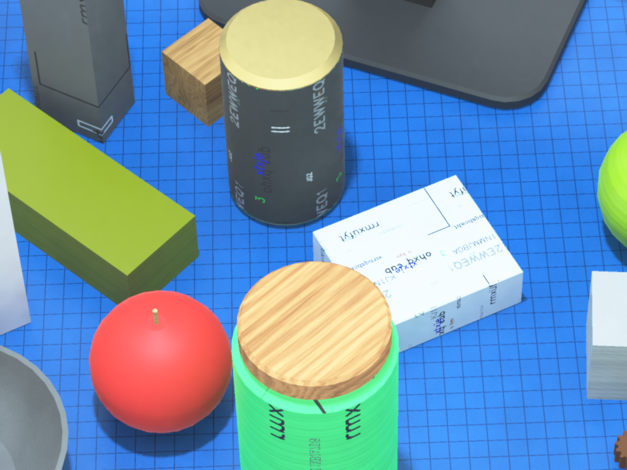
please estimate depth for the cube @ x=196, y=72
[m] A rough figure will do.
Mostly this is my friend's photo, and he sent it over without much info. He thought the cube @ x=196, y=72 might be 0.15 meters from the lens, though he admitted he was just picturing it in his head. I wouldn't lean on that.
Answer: roughly 1.45 meters
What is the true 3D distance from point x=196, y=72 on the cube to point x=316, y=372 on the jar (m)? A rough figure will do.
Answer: roughly 0.32 meters
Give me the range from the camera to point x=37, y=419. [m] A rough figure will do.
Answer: roughly 1.32 meters
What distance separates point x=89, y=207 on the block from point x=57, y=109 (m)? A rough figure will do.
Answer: roughly 0.1 meters
